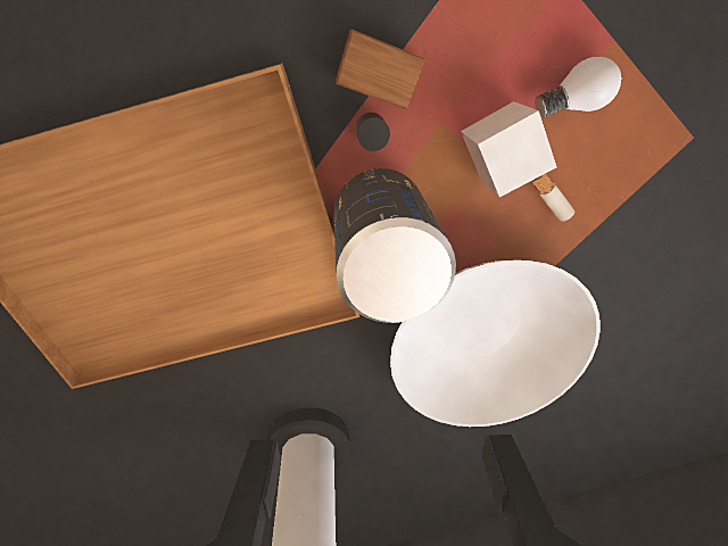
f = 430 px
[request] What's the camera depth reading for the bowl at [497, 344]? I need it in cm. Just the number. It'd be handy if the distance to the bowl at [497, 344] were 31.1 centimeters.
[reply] 43
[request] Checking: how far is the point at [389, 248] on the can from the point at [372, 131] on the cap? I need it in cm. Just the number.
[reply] 10
